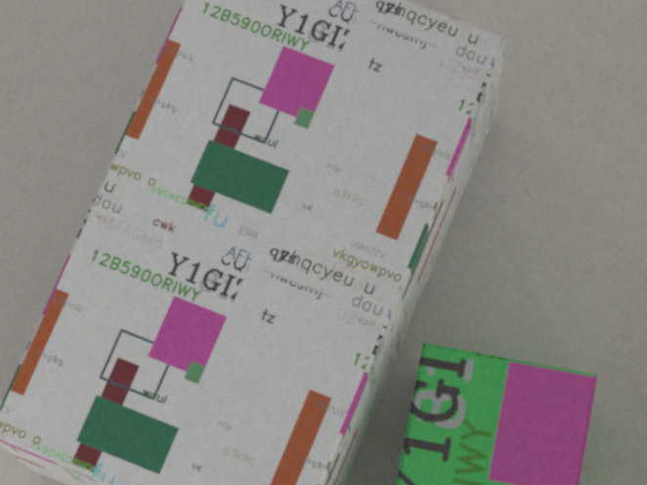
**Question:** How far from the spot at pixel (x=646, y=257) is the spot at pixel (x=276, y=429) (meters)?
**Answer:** It's about 0.122 m.

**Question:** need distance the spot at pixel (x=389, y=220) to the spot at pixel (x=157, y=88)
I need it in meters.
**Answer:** I get 0.062 m.

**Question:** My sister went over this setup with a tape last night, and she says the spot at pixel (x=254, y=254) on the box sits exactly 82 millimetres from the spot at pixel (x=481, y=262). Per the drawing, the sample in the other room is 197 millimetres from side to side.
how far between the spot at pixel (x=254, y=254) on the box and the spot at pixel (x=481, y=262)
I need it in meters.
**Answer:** Straight line: 0.082 m.

